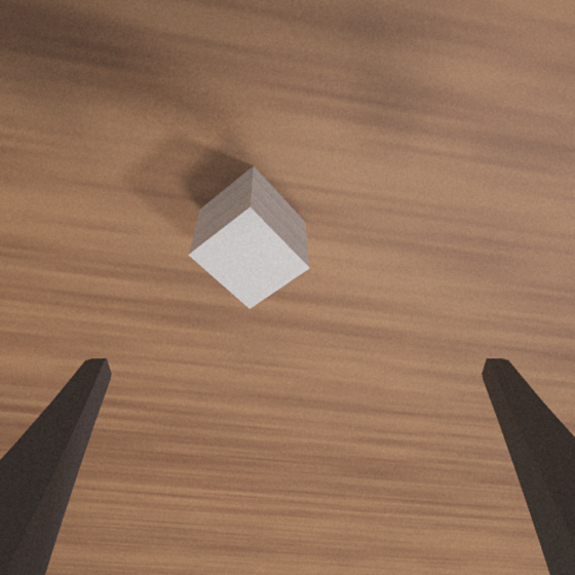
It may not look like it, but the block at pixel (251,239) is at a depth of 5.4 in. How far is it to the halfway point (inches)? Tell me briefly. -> It works out to 2.7 in.
